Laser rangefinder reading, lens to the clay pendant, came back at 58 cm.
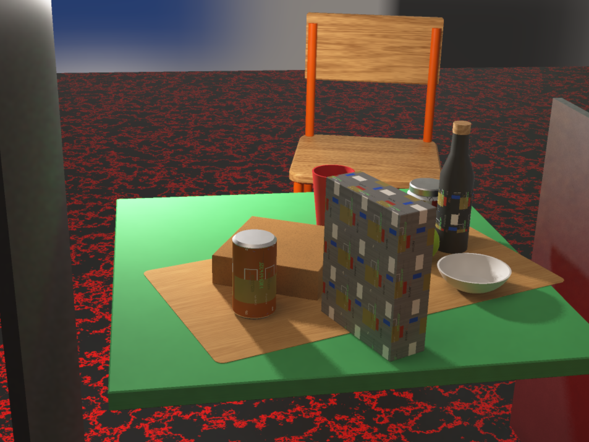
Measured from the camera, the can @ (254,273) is 129 cm away.
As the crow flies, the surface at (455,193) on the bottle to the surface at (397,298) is 40 cm.
